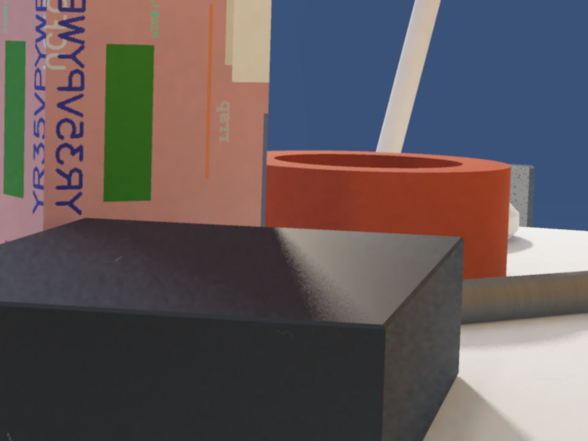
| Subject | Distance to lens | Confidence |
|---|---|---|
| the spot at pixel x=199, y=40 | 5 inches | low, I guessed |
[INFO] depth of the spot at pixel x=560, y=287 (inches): 24
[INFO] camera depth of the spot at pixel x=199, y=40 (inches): 21
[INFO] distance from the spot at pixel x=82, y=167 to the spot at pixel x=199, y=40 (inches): 2
